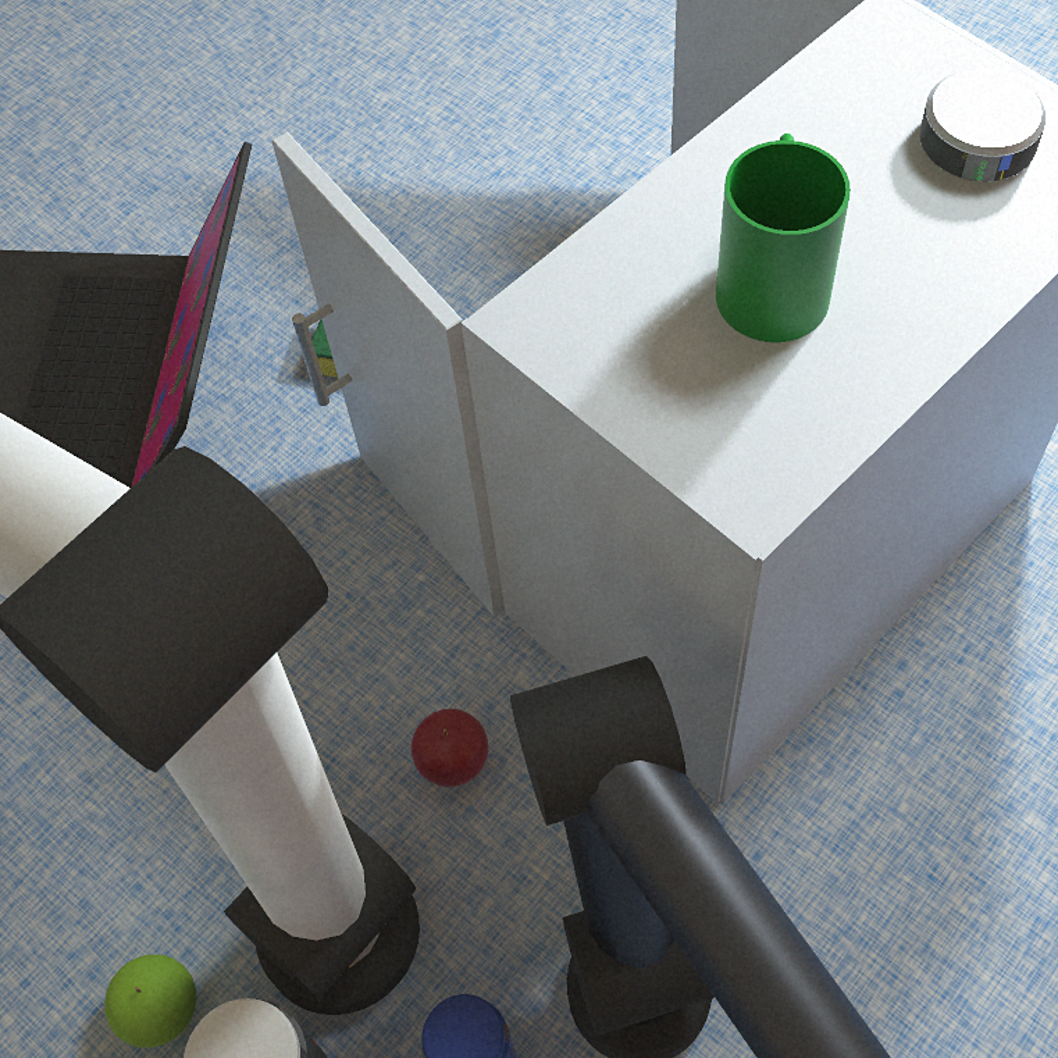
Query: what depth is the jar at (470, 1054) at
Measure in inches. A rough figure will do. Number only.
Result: 42
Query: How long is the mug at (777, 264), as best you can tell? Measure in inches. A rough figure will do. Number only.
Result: 5
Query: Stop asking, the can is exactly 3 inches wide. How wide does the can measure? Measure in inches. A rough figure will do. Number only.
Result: 3
